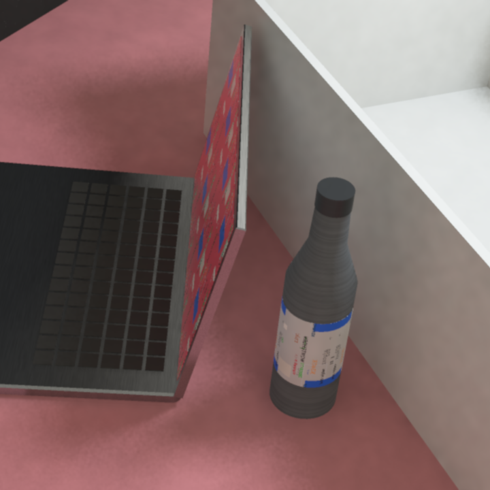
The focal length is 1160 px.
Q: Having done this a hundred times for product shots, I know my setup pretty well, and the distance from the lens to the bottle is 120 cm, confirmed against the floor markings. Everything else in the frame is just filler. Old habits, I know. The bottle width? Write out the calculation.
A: Distance = 120.0 cm (as stated)
Edges: (283, 293), (353, 303)
Apparent size = sqrt((353 - 283)^2 + (303 - 293)^2) = 71 px
True size = distance * apparent size / focal length = 120.0 * 71 / 1160 = 7.3 cm
